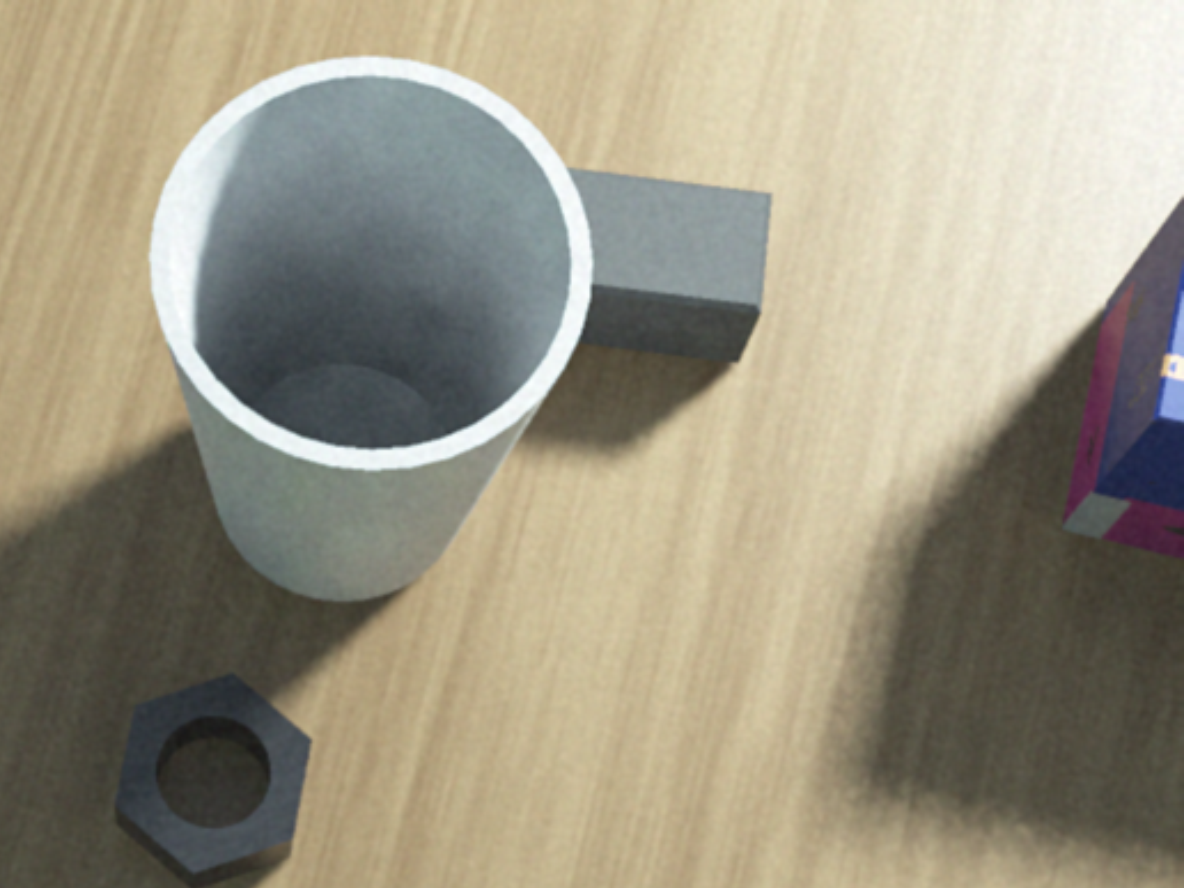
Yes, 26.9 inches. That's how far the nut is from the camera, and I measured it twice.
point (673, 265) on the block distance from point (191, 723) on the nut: 5.4 inches
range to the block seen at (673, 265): 27.3 inches
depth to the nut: 26.9 inches
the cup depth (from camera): 27.3 inches
